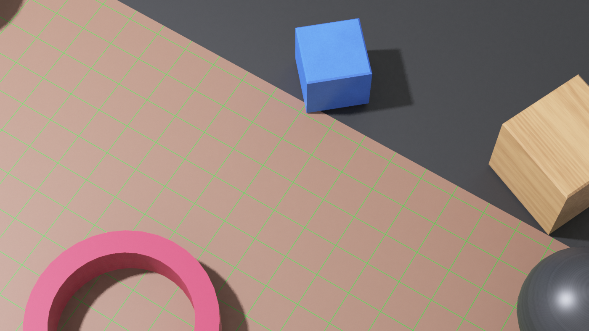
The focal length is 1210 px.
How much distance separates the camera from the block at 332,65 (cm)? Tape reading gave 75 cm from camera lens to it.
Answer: 75 cm.
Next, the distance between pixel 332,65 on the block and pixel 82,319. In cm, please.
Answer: 21.7 cm.
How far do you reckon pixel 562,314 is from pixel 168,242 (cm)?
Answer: 23.1 cm.
